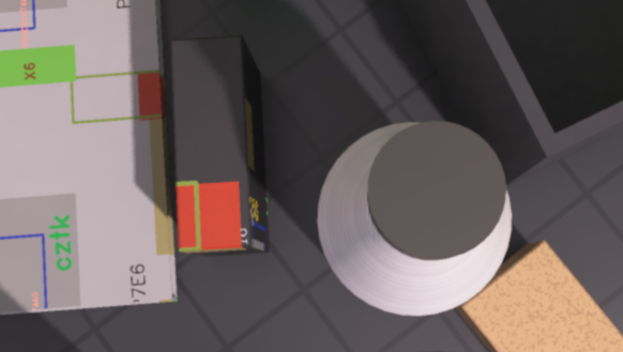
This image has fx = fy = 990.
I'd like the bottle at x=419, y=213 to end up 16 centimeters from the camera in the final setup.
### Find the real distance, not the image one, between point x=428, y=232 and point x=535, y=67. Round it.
25 centimeters

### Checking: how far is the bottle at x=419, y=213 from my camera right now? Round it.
21 centimeters

